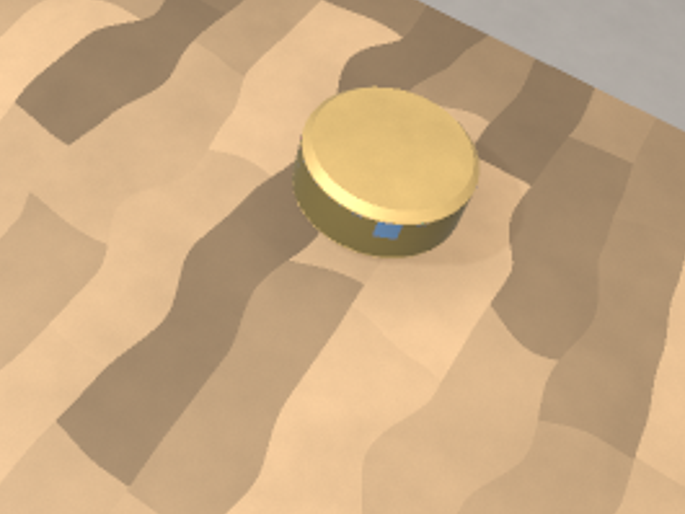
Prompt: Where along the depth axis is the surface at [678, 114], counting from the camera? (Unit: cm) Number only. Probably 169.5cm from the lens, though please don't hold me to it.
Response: 151.1

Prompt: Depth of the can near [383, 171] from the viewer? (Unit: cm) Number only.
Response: 43.9

